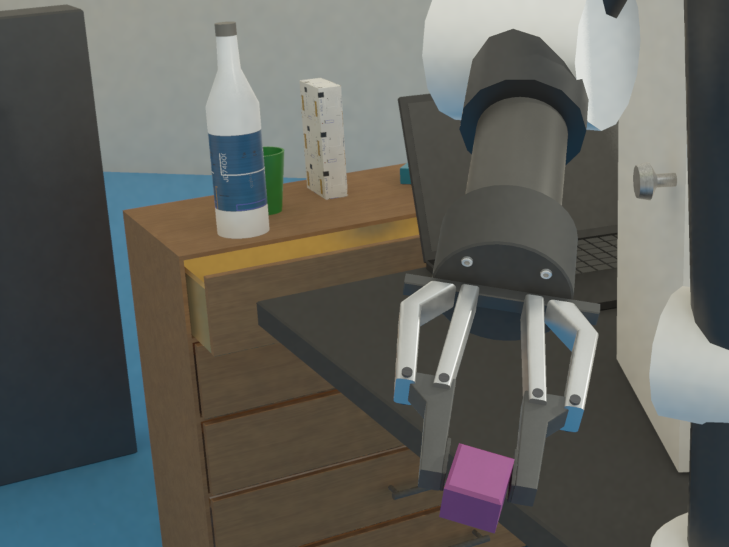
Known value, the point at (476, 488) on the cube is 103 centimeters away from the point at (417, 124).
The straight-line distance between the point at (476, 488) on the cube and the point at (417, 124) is 103 centimeters.
